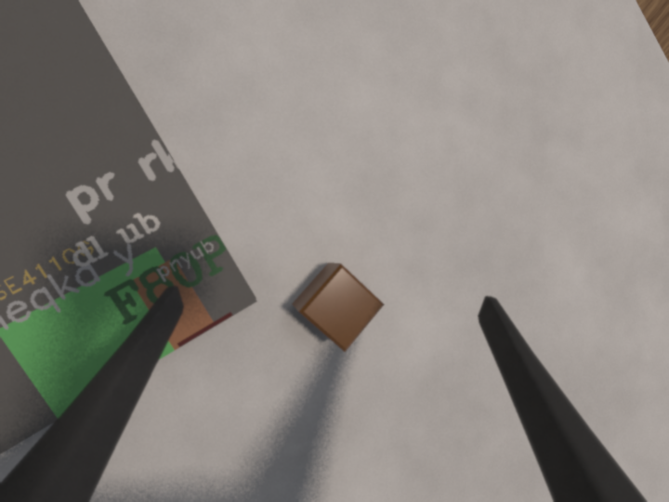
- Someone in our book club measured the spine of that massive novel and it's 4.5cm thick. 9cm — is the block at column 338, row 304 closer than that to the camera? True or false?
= False
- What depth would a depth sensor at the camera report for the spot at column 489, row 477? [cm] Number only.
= 17.3
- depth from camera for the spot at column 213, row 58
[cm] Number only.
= 14.4
